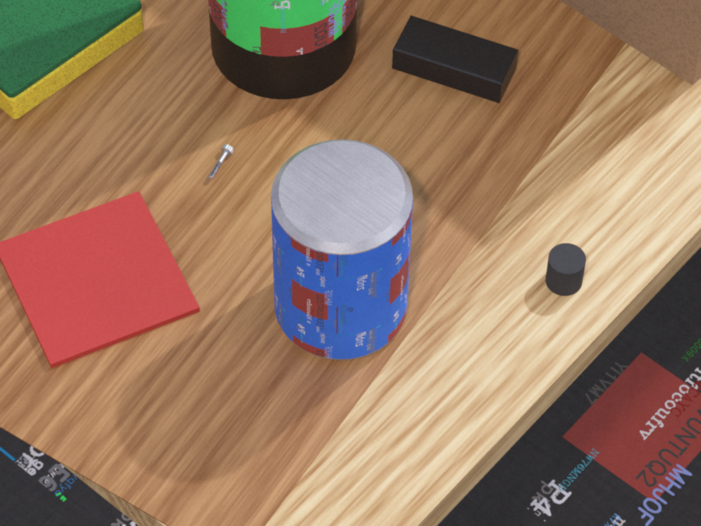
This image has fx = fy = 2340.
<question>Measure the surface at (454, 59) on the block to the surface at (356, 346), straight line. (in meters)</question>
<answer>0.21</answer>
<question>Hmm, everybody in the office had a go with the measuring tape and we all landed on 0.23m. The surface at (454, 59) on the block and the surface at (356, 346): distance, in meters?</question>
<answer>0.23</answer>
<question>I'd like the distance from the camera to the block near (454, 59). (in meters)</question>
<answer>1.53</answer>
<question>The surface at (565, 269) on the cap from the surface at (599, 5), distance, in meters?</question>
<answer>0.22</answer>
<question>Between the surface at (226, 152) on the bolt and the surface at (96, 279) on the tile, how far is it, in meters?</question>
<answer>0.13</answer>
